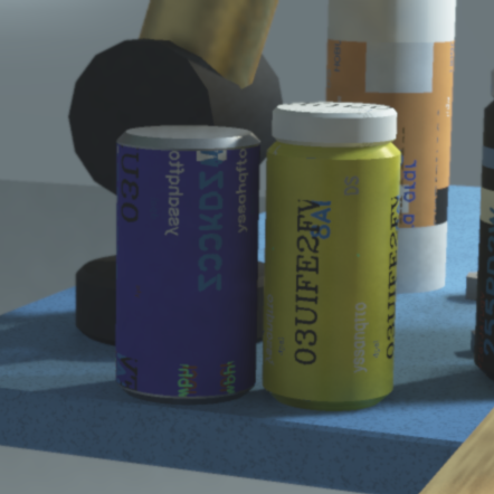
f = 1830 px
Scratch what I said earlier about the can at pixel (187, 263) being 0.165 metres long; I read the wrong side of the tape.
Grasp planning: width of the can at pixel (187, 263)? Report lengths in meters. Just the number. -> 0.064
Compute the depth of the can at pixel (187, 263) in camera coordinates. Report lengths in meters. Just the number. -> 0.82
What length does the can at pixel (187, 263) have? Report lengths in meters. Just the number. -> 0.128
